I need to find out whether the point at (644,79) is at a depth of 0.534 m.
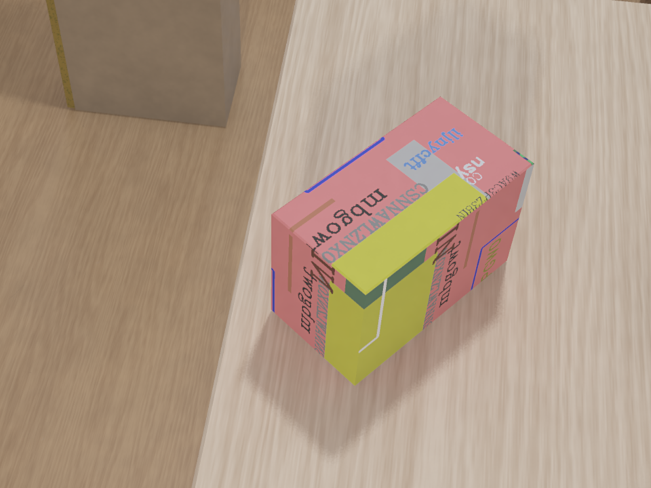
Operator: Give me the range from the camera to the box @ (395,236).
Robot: roughly 0.511 m
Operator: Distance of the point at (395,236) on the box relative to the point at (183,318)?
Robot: roughly 1.178 m
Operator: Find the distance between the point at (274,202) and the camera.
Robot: roughly 0.627 m
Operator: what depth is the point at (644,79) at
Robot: roughly 0.701 m
